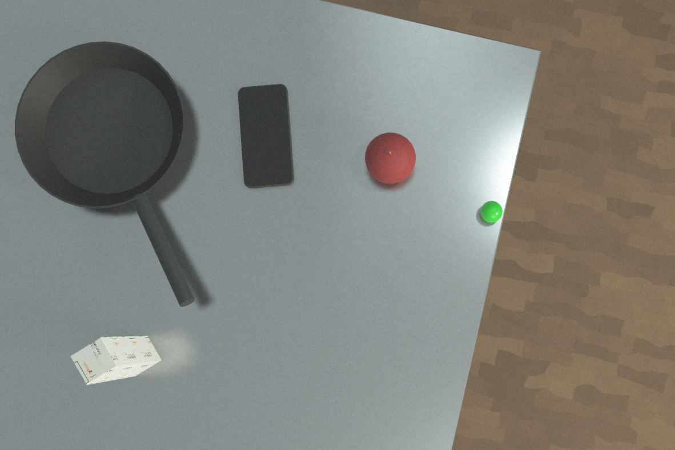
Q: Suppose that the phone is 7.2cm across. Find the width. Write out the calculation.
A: True span = 7.2 cm (given)
There's nothing to calculate: the width is 7.2 cm.
